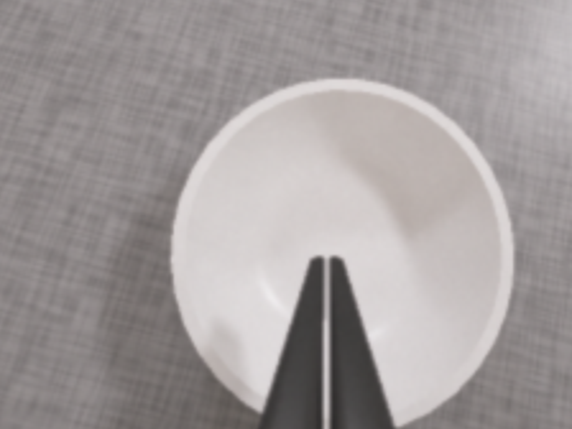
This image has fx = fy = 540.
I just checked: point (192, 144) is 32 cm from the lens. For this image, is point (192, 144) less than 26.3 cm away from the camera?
nope

